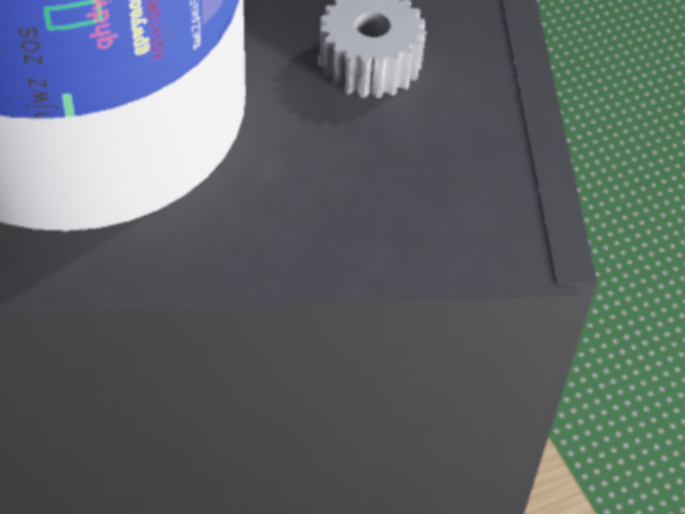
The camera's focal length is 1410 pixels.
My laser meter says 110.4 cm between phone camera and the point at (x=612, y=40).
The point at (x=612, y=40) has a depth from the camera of 110.4 cm.
